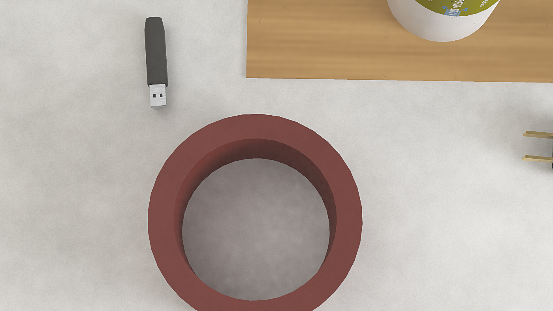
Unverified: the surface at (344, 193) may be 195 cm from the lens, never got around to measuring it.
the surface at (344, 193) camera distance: 44 cm.
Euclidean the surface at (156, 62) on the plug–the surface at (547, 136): 20 cm.
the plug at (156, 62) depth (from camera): 49 cm.
